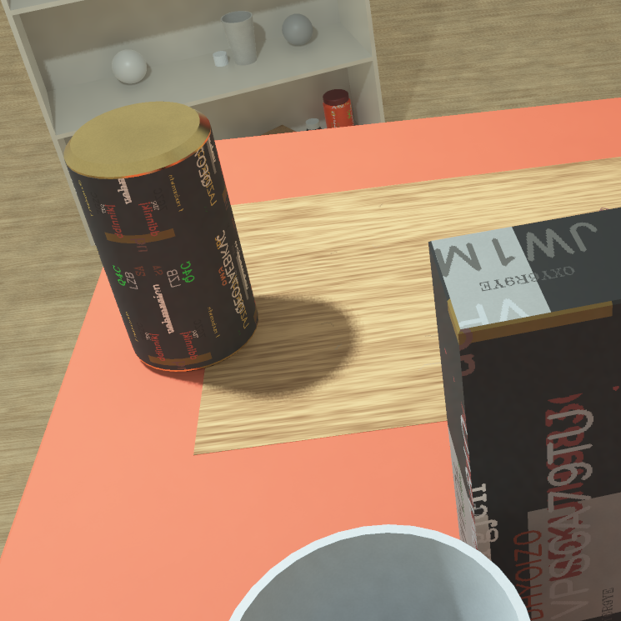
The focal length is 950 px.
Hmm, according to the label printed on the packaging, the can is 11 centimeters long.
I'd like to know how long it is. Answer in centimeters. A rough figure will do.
The answer is 11 centimeters.
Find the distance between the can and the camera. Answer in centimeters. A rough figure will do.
It's 35 centimeters away.
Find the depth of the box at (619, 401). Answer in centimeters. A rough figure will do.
Depth: 22 centimeters.
